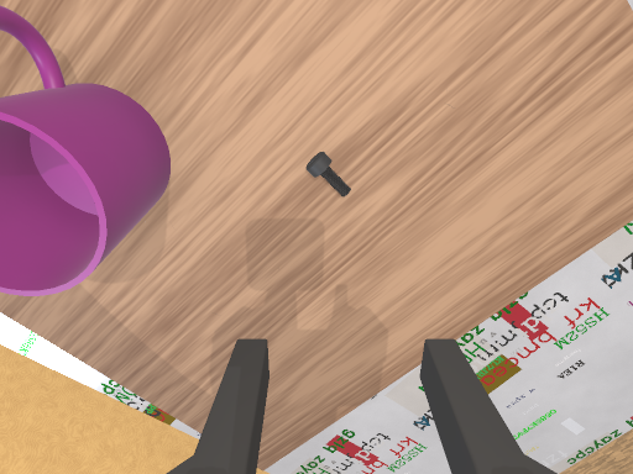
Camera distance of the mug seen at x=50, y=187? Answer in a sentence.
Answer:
The mug seen at x=50, y=187 is at a depth of 254 mm.
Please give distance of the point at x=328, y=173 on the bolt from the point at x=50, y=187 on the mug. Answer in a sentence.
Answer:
The segment joining the point at x=328, y=173 on the bolt and the point at x=50, y=187 on the mug has a length of 176 mm.
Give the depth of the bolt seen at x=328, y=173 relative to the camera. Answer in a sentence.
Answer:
The range from the camera to the bolt seen at x=328, y=173 is 248 mm.
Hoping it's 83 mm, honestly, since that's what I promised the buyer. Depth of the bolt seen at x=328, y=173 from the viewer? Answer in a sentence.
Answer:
Measured from the camera, the bolt seen at x=328, y=173 is 248 mm away.
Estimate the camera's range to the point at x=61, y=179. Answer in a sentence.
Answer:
Seen from the camera, the point at x=61, y=179 lies at a depth of 252 mm.
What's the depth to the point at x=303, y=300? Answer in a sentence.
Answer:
Measured from the camera, the point at x=303, y=300 is 302 mm away.
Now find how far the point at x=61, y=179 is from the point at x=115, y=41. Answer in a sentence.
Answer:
The Euclidean distance from the point at x=115, y=41 to the point at x=61, y=179 measures 92 mm.
